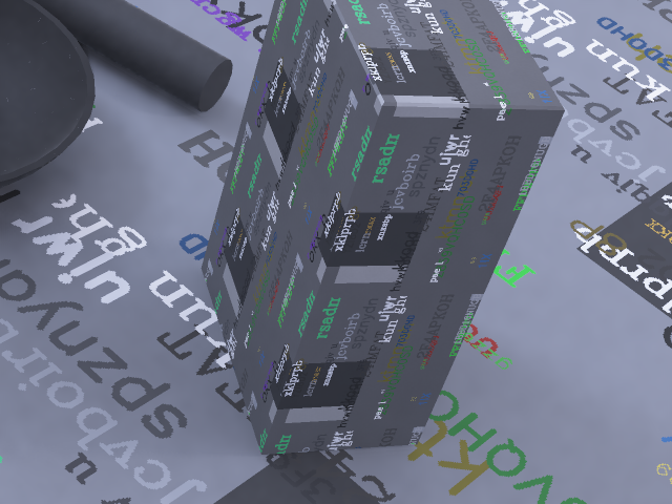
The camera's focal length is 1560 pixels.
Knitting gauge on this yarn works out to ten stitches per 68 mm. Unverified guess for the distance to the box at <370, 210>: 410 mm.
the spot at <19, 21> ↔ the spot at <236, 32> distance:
114 mm
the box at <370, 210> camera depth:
456 mm
